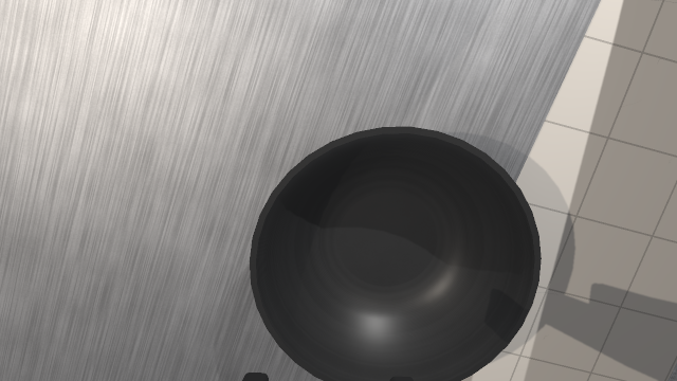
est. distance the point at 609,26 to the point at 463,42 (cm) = 7.3
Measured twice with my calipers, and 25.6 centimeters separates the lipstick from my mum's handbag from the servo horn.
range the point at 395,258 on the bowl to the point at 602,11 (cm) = 16.3
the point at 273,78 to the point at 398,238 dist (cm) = 10.8
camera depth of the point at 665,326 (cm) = 28.9
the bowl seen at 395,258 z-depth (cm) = 27.4
